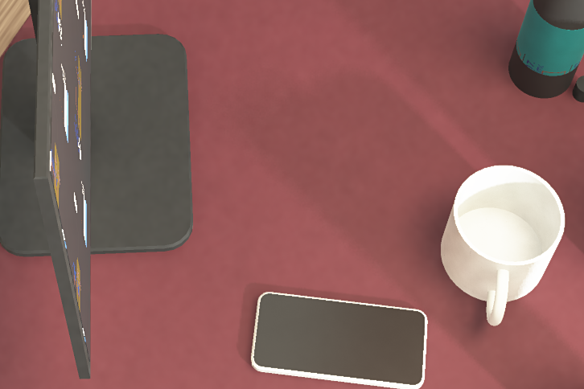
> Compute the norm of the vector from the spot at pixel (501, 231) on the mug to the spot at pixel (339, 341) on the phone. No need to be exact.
Roughly 18 cm
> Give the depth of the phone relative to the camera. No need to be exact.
Roughly 117 cm
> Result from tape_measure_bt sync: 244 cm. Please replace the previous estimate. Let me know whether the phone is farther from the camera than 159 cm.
Yes
